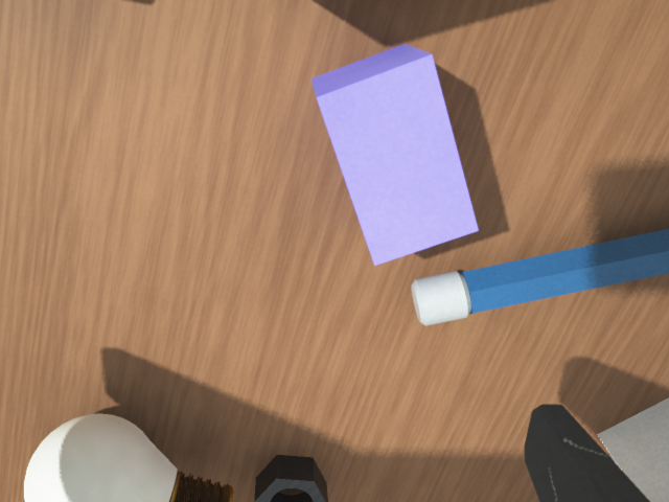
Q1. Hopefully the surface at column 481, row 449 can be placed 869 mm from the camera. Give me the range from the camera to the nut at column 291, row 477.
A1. That's 145 mm.

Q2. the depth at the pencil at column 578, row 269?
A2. It's 126 mm away.

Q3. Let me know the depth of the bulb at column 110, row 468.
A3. 123 mm from the camera.

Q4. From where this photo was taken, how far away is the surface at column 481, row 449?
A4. Depth: 155 mm.

